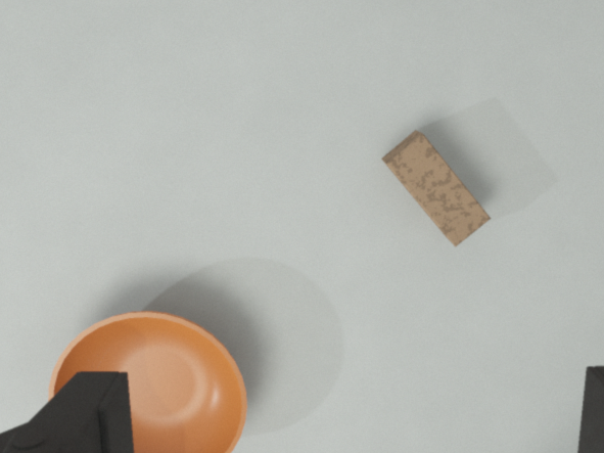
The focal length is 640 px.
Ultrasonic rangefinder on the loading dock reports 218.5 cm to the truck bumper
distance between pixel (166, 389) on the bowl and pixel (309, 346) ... 9.4 cm
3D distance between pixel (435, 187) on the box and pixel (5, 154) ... 24.7 cm
